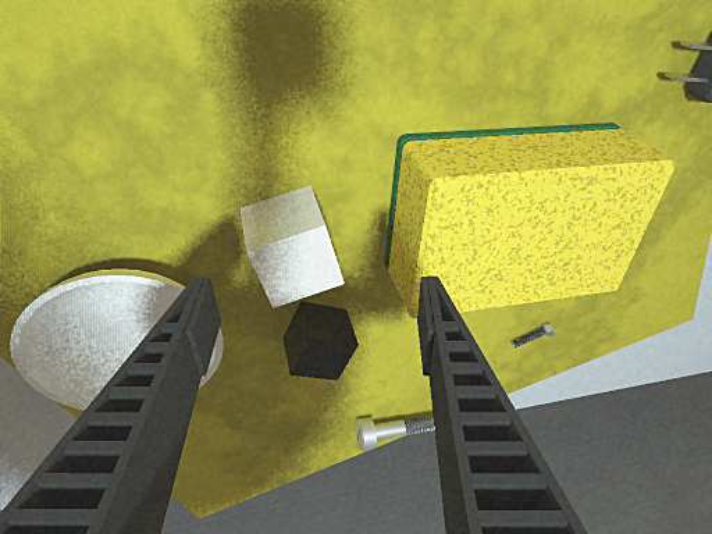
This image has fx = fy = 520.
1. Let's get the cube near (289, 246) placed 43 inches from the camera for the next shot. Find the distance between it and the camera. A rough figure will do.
8 inches
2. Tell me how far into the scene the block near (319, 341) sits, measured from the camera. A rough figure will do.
9 inches
